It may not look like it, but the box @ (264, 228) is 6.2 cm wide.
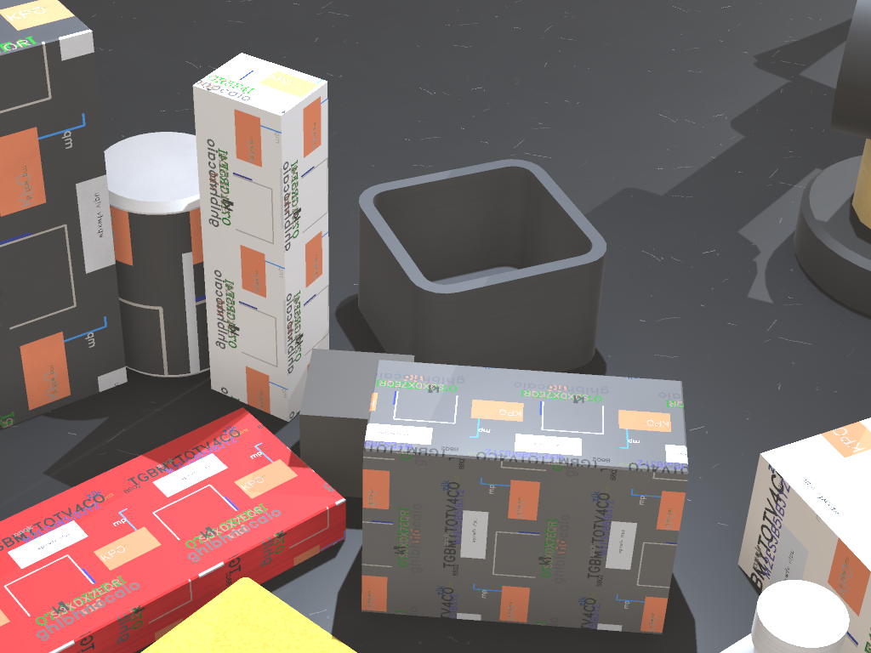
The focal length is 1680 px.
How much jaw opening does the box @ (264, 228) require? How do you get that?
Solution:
Real size ≈ 6.2 cm (from the question)
No estimate is needed, so the answer is 6.2 cm.
